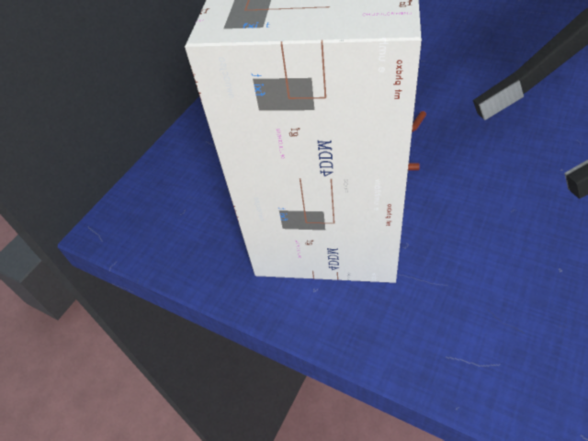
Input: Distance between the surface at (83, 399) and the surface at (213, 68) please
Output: 1247 millimetres.
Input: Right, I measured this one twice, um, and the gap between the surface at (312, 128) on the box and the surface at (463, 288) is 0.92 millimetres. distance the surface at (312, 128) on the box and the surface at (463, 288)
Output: That 0.92 millimetres doesn't fit this picture. I'd estimate 163 millimetres.
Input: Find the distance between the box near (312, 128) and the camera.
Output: 235 millimetres.
